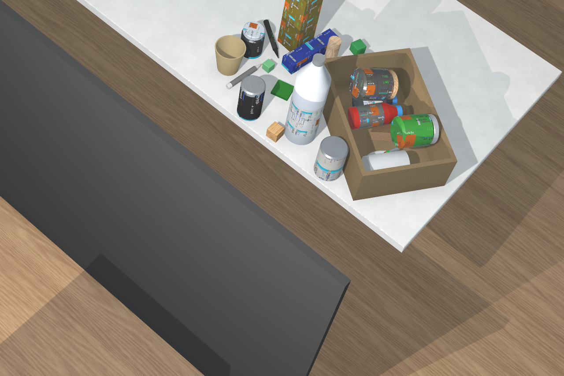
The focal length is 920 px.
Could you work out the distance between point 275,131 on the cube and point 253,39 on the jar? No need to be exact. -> 0.3 m
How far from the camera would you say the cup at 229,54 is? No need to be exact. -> 2.6 m
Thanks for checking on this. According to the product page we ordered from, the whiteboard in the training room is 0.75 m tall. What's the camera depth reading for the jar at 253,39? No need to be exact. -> 2.5 m
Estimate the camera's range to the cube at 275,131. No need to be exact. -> 2.4 m
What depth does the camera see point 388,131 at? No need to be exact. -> 2.4 m
